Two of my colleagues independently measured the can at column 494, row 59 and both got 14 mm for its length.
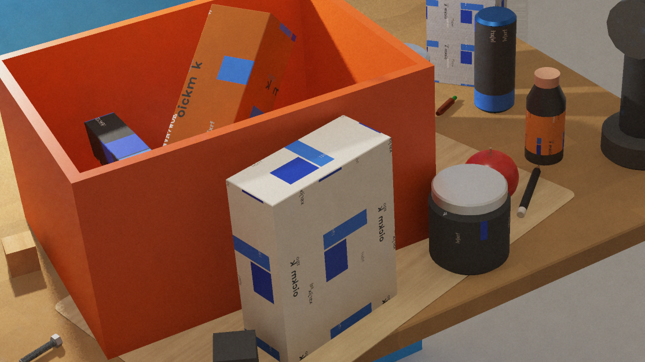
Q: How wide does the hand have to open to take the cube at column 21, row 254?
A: 3 cm
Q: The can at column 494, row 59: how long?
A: That 14 mm doesn't fit this picture. I'd estimate 14 cm.
